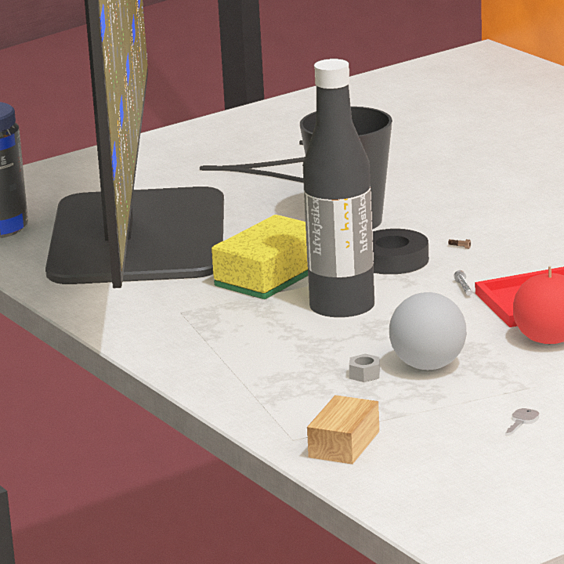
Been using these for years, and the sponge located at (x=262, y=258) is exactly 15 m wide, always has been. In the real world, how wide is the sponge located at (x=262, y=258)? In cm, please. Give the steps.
15 m can't be right, so I'll go by the picture.
Distance from the camera ≈ 226.0 cm
Edges: (215, 285), (305, 238)
Apparent size = √((305 - 215)² + (285 - 238)²) = 102 px
Focal length ≈ 2410 px
Physical size = distance from the camera · apparent size / focal length = 226.0 · 102 / 2410 = 9.6 cm
